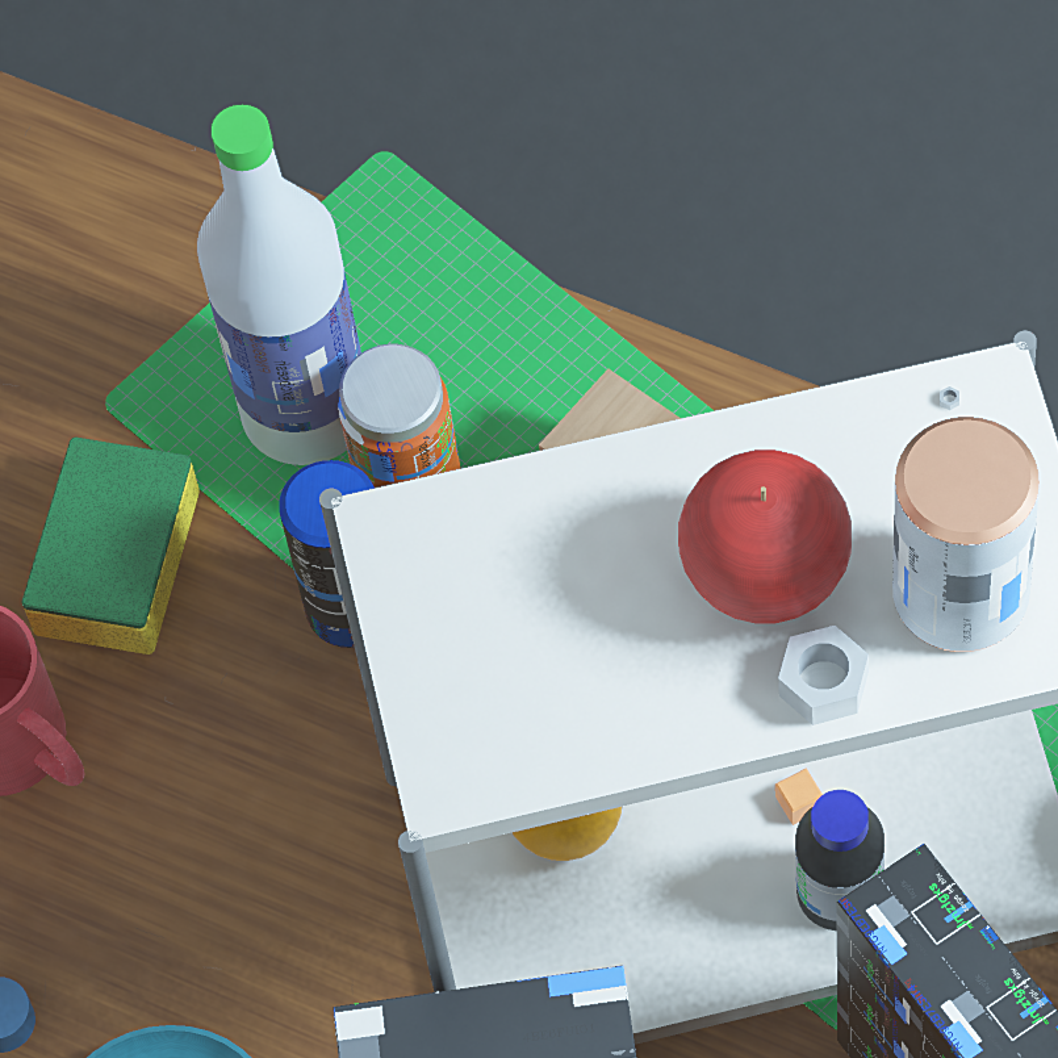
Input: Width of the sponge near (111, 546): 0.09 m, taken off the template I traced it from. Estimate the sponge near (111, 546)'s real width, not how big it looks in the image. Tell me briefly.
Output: 0.09 m wide.
